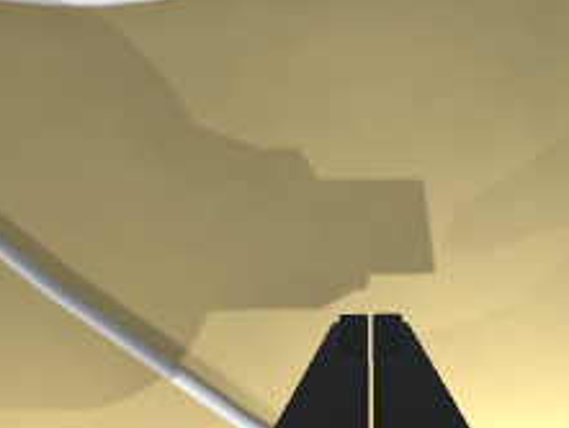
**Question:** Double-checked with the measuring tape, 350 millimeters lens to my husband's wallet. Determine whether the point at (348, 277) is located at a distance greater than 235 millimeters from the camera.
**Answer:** no

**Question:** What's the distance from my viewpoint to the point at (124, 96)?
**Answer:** I'd estimate 181 millimeters.

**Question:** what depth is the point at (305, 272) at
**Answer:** The depth is 170 millimeters.

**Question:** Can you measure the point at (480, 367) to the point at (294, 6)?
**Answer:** It comes to 104 millimeters.

